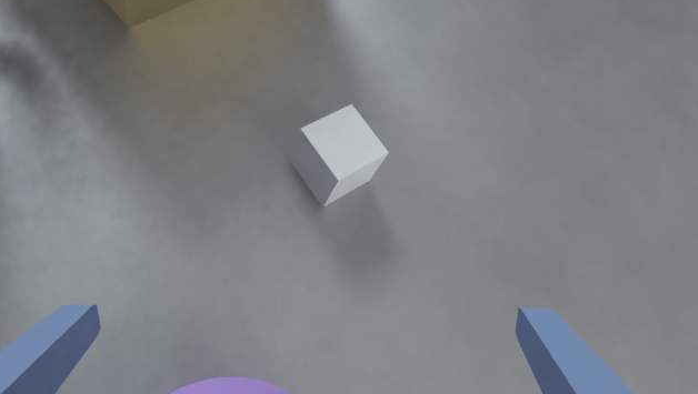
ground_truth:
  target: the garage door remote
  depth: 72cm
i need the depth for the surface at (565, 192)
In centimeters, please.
roughly 26cm
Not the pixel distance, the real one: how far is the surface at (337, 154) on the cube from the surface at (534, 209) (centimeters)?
roughly 11cm
